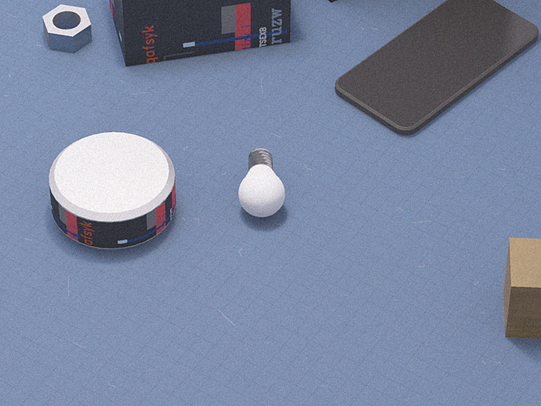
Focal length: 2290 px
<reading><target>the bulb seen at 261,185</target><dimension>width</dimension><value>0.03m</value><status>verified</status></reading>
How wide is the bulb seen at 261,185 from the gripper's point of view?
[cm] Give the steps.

Physical span = 3.0 cm (given)
Answer: 3.0 cm
